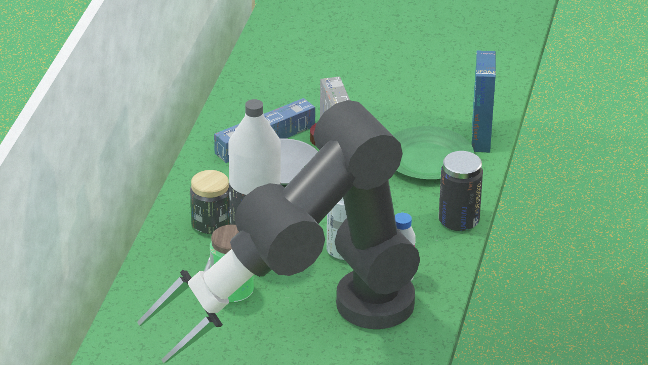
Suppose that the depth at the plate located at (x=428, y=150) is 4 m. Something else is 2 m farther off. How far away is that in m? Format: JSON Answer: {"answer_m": 6}
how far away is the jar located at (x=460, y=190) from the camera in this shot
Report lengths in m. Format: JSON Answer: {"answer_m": 3.75}
